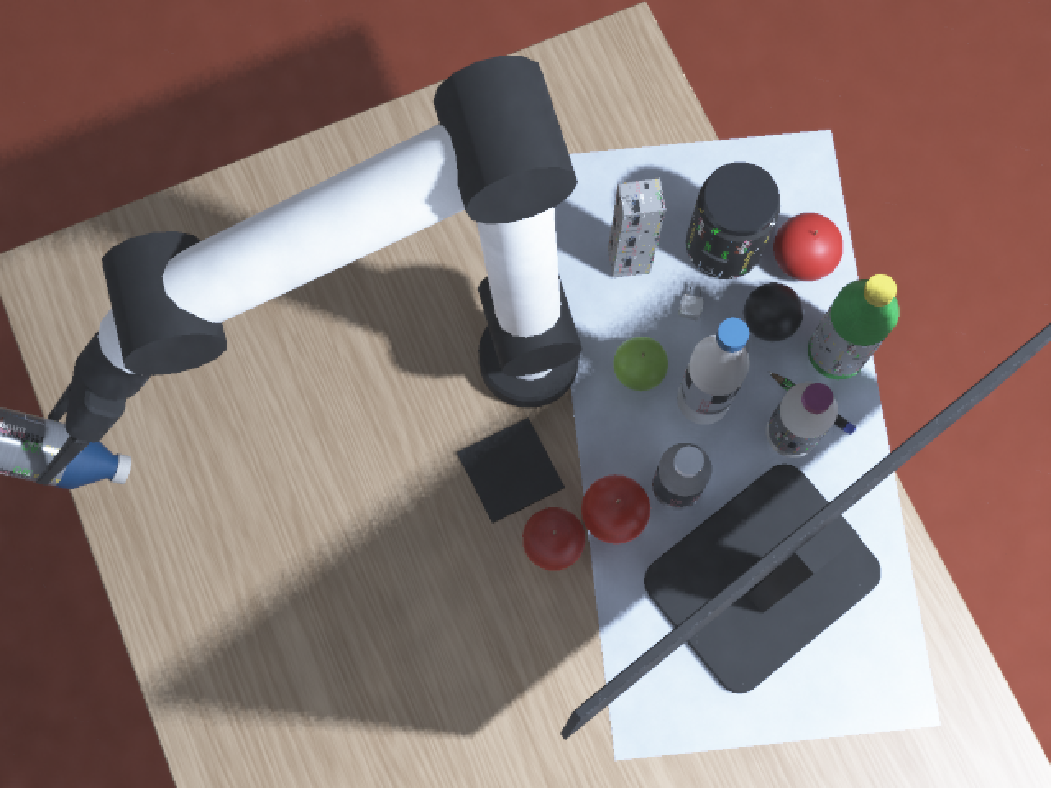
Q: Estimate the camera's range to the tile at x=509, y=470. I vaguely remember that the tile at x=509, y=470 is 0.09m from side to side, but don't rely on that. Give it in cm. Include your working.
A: Actual size ≈ 8.9 cm
Edges: (474, 488), (546, 452)
Apparent size = √((546 - 474)² + (488 - 452)²) = 80 px
Focal length ≈ 1380 px
Depth = focal length · actual size / apparent size = 1380 · 8.9 / 80 = 153.5 cm
